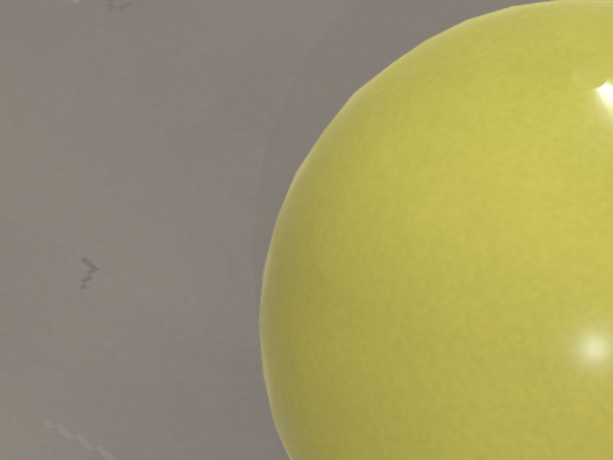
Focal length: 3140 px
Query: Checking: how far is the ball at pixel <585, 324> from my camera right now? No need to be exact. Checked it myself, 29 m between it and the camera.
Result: That 29 m doesn't fit this picture. I'd estimate 29 cm.
